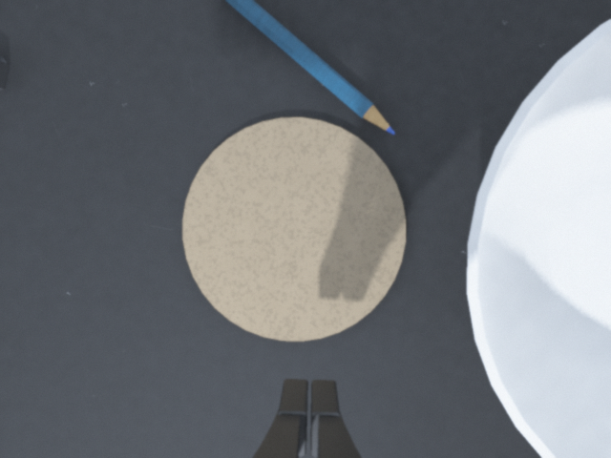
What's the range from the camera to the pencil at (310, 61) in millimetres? 151
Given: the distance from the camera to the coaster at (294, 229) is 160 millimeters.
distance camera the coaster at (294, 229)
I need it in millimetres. 160
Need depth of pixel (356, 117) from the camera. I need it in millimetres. 160
